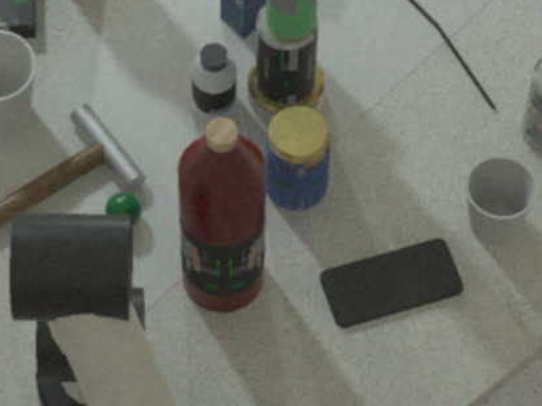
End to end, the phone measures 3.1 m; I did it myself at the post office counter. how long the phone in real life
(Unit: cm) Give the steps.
3.1 m can't be right, so I'll go by the picture.
Depth ≈ 258.3 cm
Edges: (327, 301), (454, 264)
Size in the image = sqrt((454 - 327)^2 + (301 - 264)^2) = 132 px
Focal length ≈ 2430 px
True size = depth * size in the image / focal length = 258.3 * 132 / 2430 = 14.0 cm
